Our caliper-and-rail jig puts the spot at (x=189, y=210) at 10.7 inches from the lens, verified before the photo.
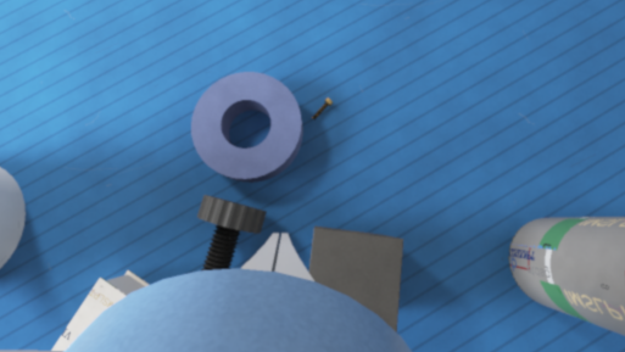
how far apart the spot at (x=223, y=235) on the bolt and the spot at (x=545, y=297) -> roughly 9.3 inches
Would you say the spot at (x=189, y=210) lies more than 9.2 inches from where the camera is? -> yes
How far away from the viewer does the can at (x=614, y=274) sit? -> roughly 6.6 inches
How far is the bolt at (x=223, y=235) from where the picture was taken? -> roughly 9.4 inches
